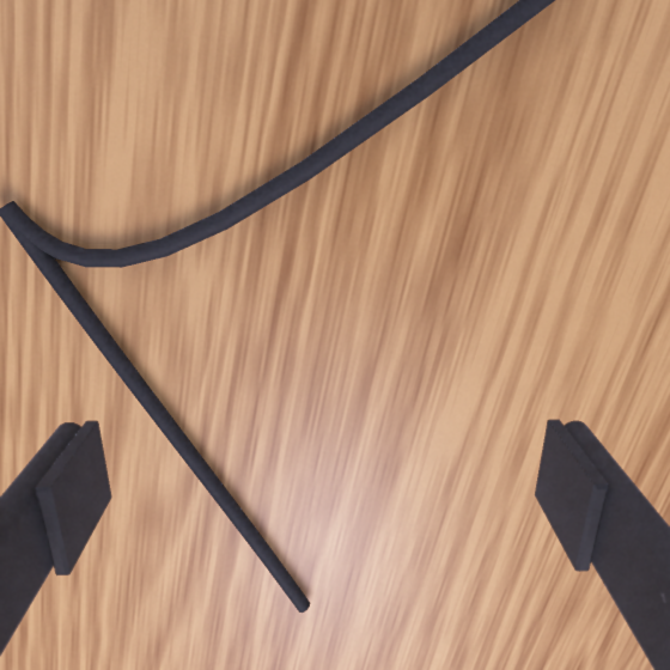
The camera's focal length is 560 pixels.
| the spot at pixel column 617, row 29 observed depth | 16cm |
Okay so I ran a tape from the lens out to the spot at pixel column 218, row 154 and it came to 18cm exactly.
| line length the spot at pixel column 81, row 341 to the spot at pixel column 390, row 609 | 17cm |
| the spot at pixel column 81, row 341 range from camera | 20cm |
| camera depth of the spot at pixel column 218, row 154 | 18cm |
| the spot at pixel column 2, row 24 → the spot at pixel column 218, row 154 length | 7cm |
